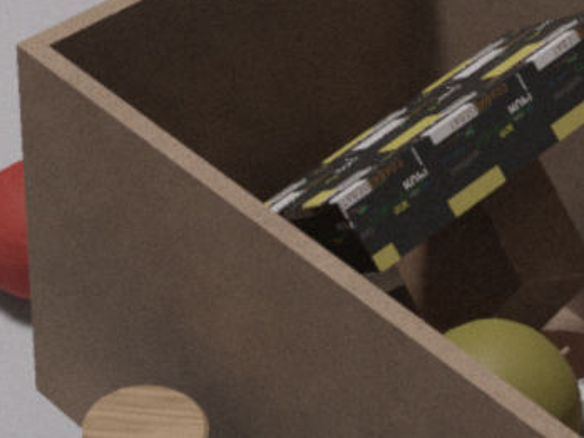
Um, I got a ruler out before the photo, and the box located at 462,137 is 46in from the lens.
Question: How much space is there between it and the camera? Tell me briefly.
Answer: 46in, as you mentioned.

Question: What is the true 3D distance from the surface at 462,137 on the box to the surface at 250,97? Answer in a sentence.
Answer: It comes to 7.5in.

